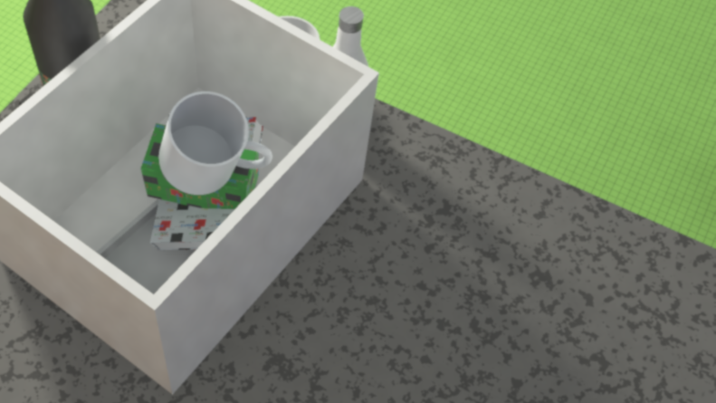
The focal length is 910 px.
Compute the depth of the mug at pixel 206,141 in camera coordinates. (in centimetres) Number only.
110.8

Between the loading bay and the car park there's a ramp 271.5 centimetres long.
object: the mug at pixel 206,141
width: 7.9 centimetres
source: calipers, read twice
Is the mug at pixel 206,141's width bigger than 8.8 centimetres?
No

